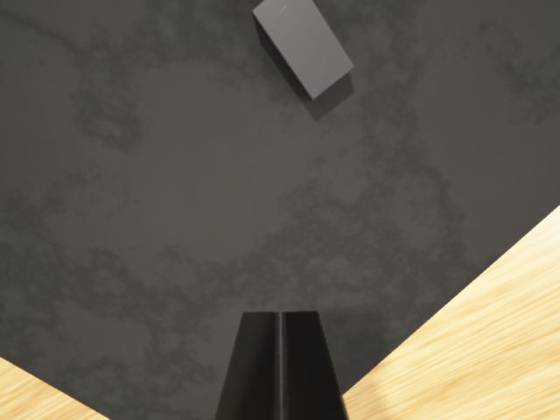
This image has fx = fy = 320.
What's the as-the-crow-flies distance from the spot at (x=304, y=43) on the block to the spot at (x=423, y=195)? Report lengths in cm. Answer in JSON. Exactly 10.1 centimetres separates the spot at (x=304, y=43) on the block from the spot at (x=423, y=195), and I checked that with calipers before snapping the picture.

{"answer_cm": 10.1}

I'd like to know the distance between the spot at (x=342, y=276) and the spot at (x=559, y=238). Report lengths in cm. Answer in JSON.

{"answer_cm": 12.5}

